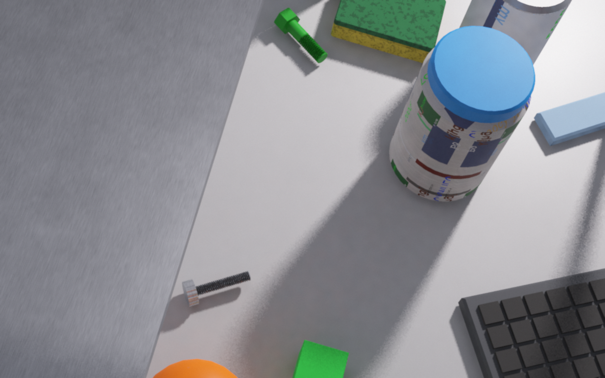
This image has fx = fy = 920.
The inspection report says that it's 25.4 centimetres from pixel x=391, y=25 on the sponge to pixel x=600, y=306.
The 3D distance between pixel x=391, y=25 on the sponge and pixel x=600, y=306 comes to 25.4 centimetres.
